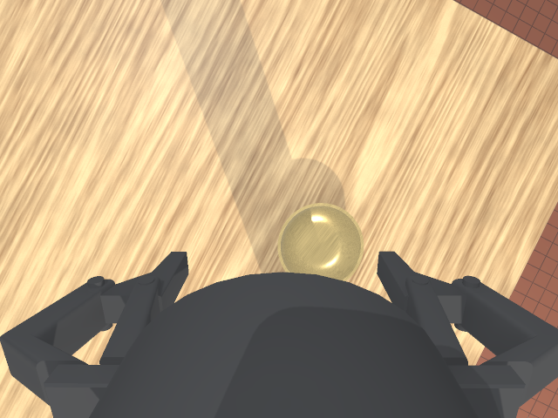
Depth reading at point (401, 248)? around 382 mm
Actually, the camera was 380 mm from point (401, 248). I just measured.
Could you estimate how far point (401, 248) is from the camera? 380 mm
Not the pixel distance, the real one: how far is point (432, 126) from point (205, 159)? around 245 mm
